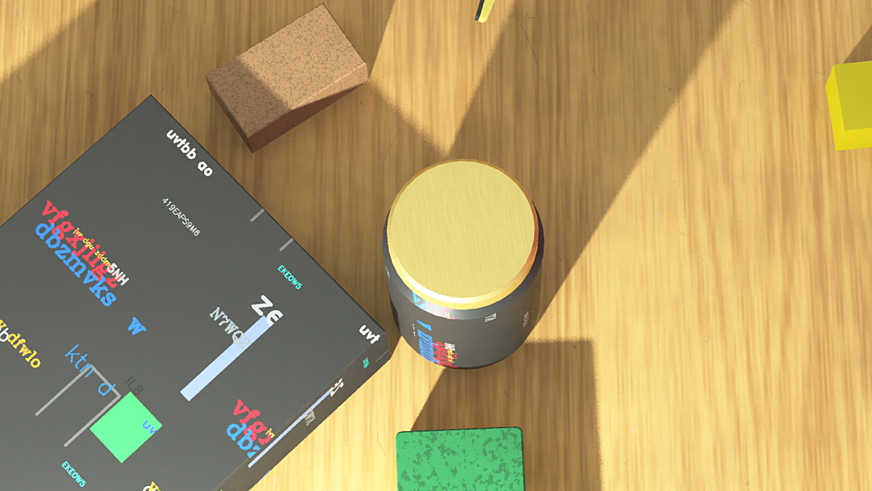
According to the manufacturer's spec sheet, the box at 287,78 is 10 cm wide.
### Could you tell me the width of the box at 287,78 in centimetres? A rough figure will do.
10 cm

